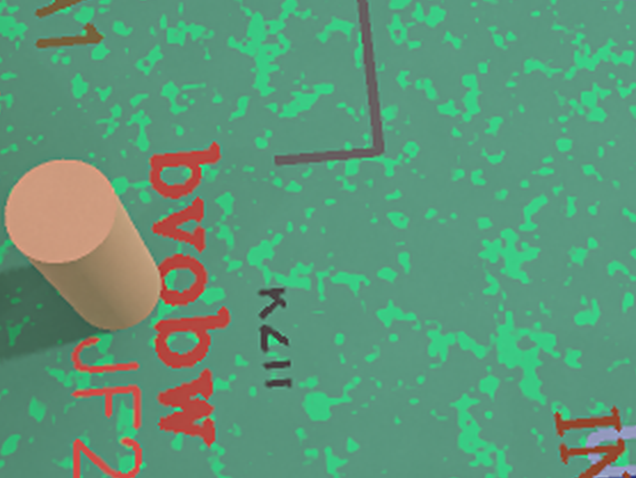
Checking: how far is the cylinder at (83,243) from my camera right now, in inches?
6.9
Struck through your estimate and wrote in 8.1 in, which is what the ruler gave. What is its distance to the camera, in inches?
8.1
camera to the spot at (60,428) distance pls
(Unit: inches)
9.7
